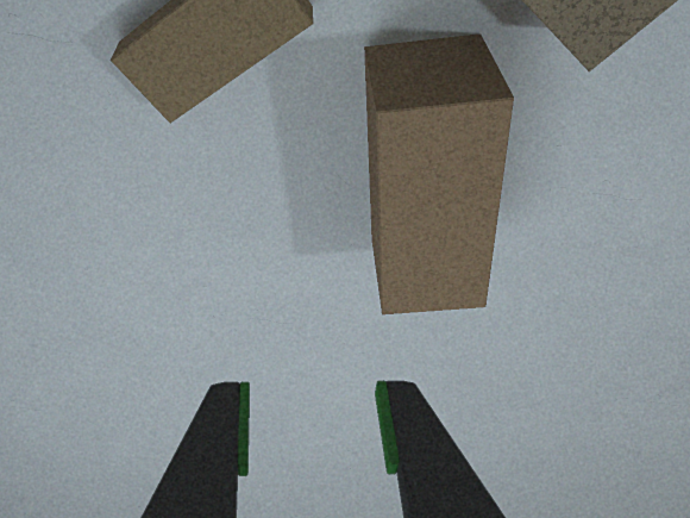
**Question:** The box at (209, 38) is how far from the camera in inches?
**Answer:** ~12.4 in

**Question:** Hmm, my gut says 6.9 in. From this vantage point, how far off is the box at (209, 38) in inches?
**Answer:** ~12.4 in

